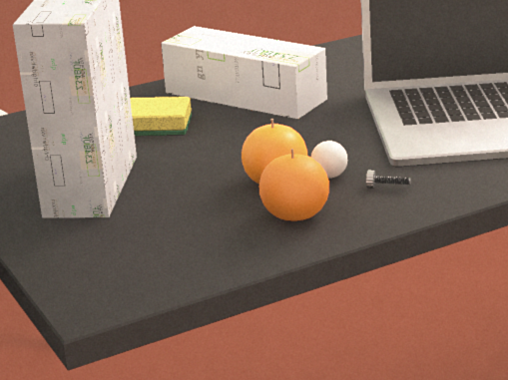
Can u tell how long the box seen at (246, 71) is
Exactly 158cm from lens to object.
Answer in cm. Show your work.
Depth: about 158.0 cm (given)
Opposite edges: (163, 58), (326, 86)
Apparent span = sqrt((326 - 163)^2 + (86 - 58)^2) = 165 px
Focal length: about 1260 px
True span = depth * apparent span / focal length = 158.0 * 165 / 1260 = 20.7 cm
